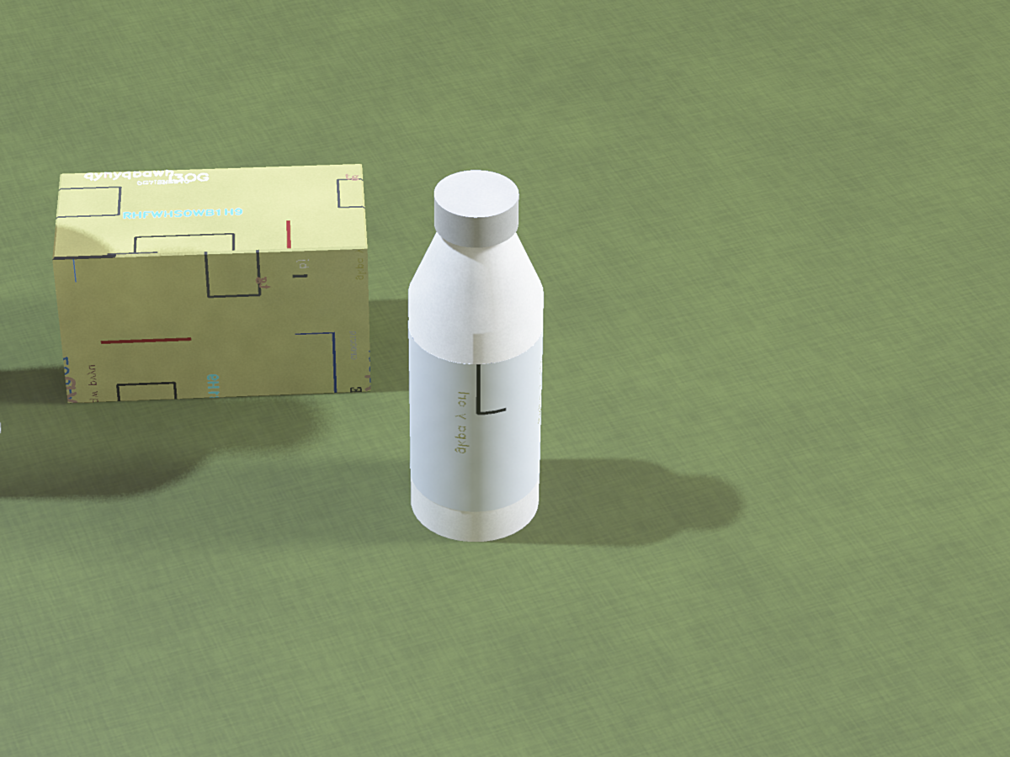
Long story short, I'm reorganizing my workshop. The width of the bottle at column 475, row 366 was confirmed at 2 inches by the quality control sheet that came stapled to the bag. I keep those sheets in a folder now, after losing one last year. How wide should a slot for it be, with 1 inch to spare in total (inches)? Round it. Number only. 3
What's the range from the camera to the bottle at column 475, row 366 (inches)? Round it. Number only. 41
